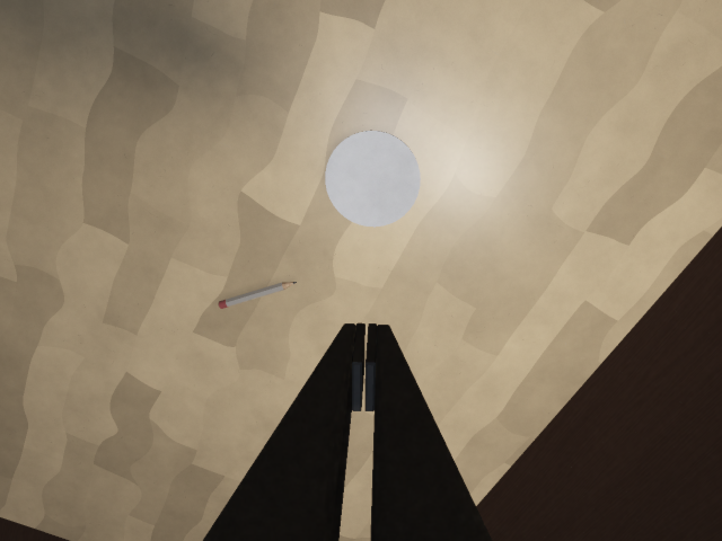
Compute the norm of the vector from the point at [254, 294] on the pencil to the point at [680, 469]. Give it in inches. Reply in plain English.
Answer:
Around 74.9 in.
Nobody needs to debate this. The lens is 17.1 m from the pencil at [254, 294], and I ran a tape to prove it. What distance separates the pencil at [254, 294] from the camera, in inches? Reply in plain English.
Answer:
It looks closer to 17.1 in, so I'd double-check that 17.1 m.
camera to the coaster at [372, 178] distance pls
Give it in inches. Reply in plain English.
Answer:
15.1 in.
